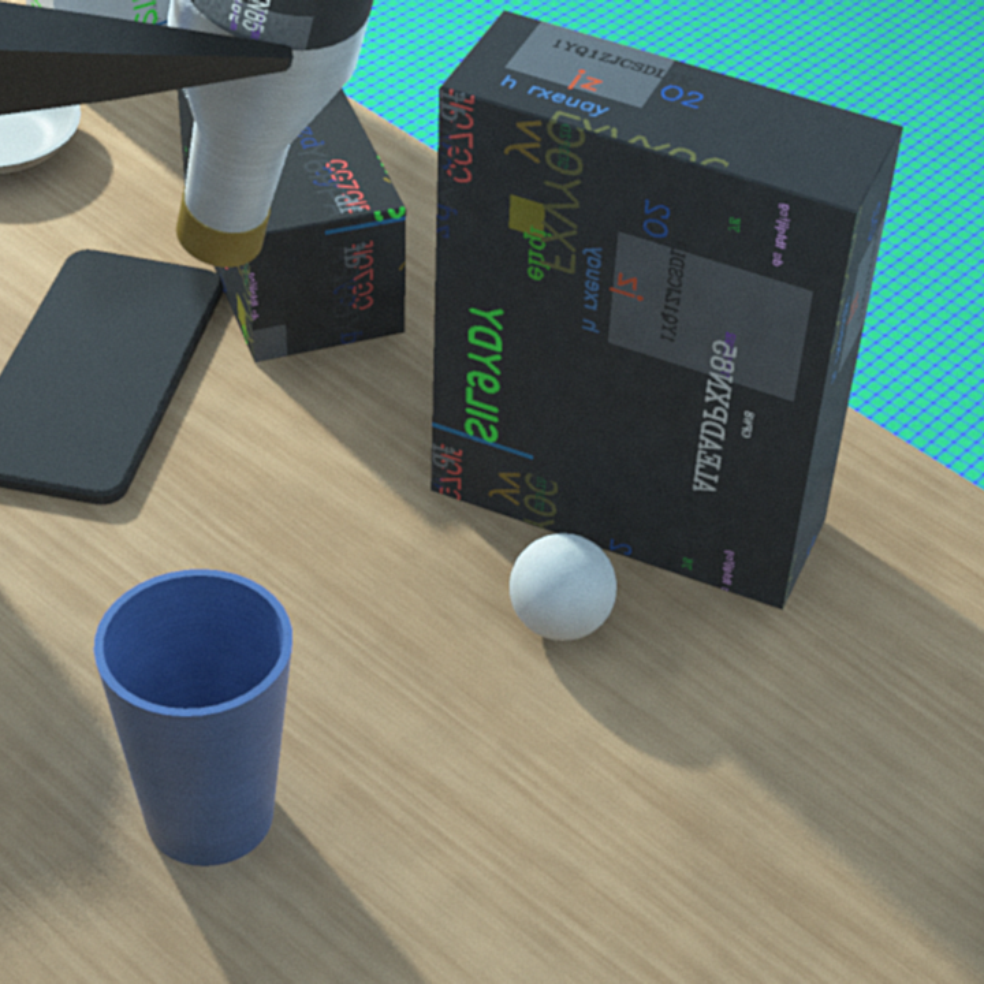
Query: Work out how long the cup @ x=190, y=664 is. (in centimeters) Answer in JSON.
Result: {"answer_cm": 10.7}
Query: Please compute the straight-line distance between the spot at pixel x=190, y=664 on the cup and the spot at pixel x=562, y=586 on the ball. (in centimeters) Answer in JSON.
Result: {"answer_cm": 15}
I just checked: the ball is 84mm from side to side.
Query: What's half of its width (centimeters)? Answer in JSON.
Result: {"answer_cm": 4.2}
